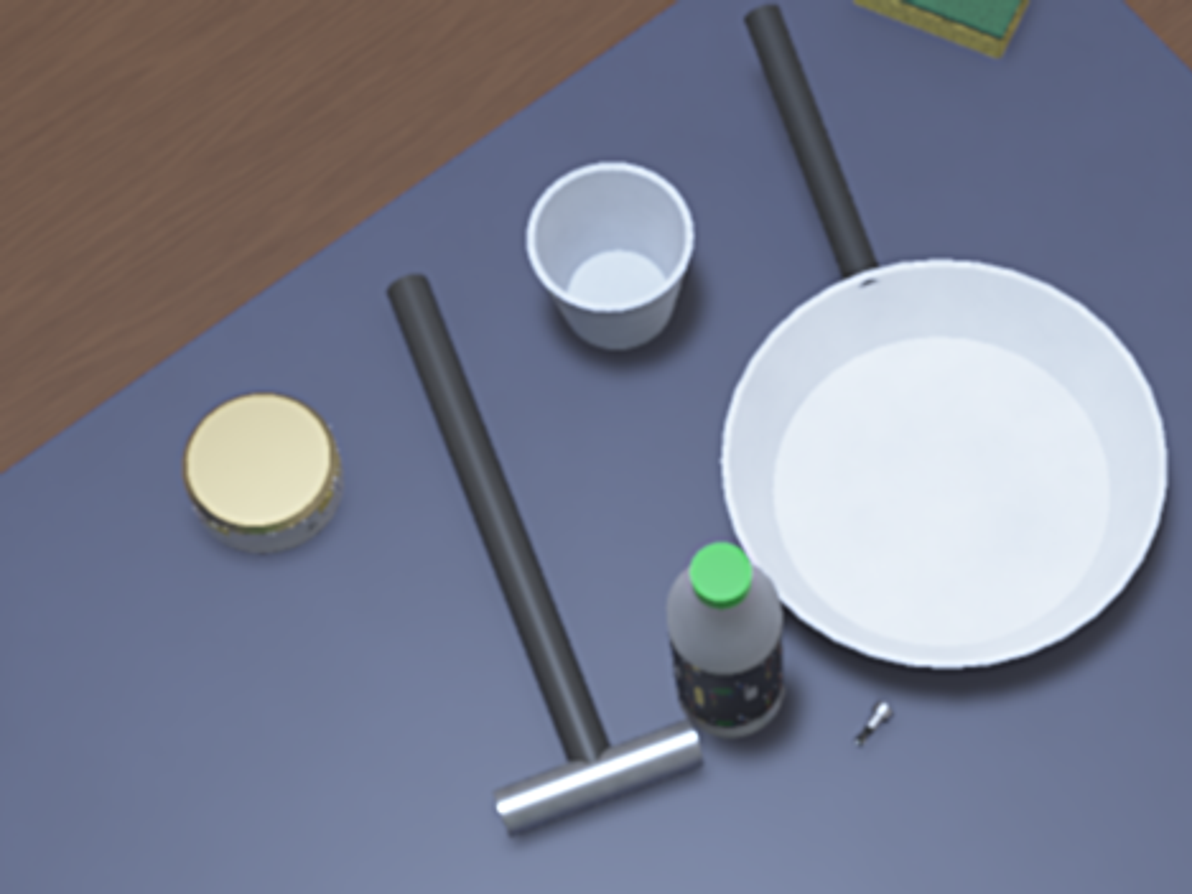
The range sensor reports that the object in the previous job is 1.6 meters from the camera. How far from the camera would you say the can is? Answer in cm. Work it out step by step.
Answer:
Real span ≈ 8.4 cm
Edge pixels: (188, 497), (336, 448)
Apparent span = √((336 - 188)² + (497 - 448)²) = 156 px
Focal length ≈ 3240 px
Depth = focal length × real span / apparent span = 3240 × 8.4 / 156 = 174.5 cm
